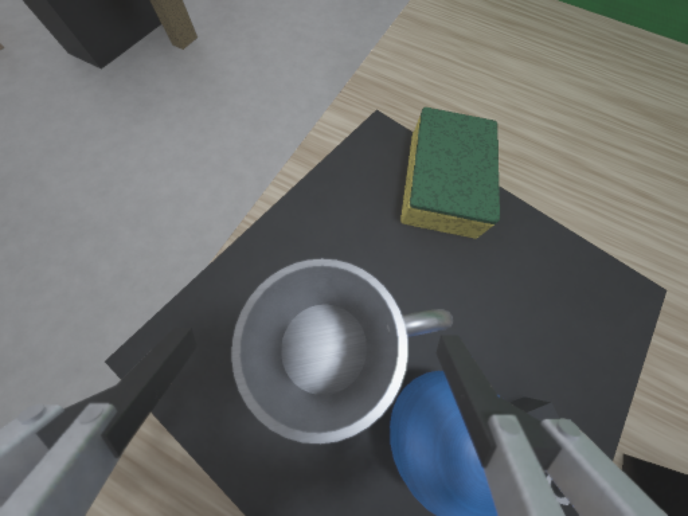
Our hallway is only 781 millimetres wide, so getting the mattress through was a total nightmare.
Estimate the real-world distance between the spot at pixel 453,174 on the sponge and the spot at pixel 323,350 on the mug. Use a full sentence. The segment joining the spot at pixel 453,174 on the sponge and the spot at pixel 323,350 on the mug has a length of 168 millimetres.
